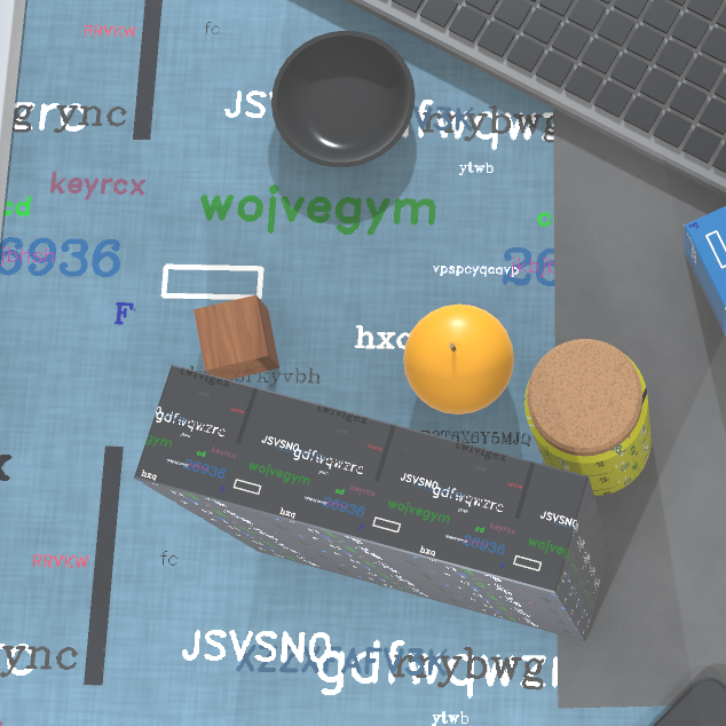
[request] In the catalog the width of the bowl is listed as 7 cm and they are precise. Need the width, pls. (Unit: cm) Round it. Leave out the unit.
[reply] 7
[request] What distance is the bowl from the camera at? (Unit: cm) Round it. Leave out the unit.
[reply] 110
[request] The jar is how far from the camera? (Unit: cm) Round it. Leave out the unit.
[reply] 93
